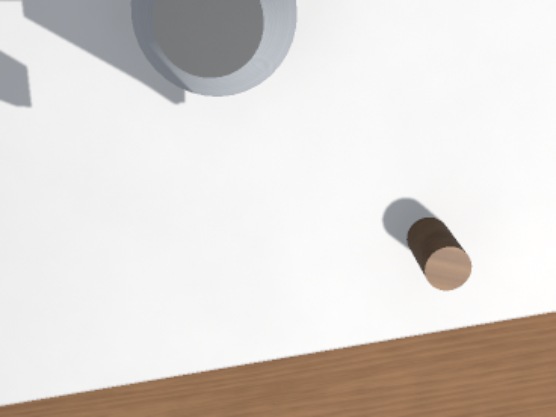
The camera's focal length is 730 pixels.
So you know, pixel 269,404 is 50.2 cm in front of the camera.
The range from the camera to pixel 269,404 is 50.2 cm.
